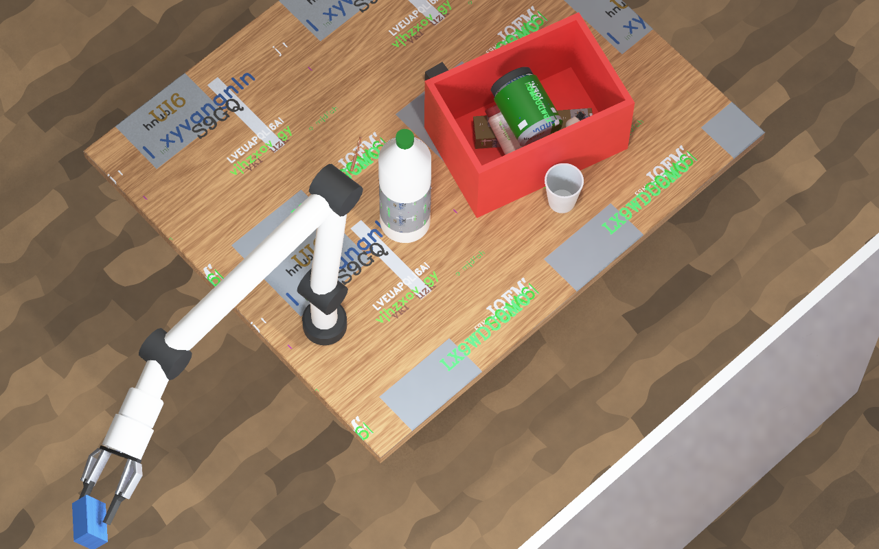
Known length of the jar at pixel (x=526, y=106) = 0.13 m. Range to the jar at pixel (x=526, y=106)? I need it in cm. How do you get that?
Physical size = 13.0 cm, as given
Opposite edges: (507, 73), (543, 136)
Size in the image = sqrt((543 - 507)**2 + (136 - 73)**2) = 73 px
Focal length ~ 2740 px
Distance = focal length * physical size / size in the image = 2740 * 13.0 / 73 = 487.9 cm
